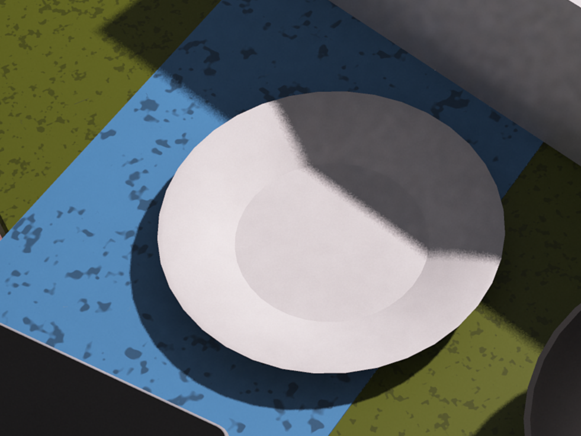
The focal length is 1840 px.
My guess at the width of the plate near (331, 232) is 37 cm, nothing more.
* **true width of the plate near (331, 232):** 18.2 cm
